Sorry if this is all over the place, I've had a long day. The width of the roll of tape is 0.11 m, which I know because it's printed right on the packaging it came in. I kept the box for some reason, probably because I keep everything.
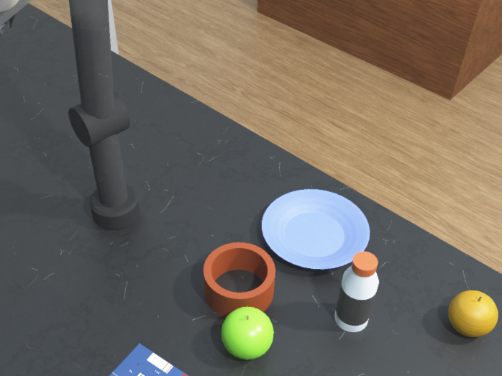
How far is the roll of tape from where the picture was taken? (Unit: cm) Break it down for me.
Physical span = 11.0 cm, as given
Opposite edges: (203, 280), (274, 280)
Span in the image = 274 - 203 = 71 px
Focal length ~ 640 px
Distance from the camera = focal length * physical span / span in the image = 640 * 11.0 / 71 = 99.2 cm
